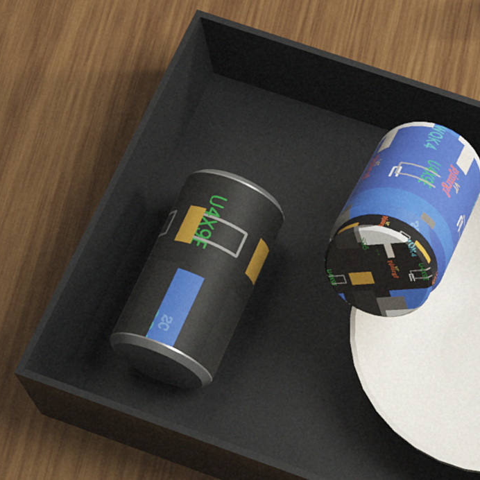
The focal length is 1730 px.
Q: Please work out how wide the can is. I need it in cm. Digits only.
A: 6.4
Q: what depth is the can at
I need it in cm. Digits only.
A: 102.9
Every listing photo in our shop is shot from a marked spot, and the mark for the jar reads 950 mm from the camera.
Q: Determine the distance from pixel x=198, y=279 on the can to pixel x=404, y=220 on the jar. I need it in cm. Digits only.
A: 15
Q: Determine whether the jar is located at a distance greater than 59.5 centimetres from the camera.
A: Yes.
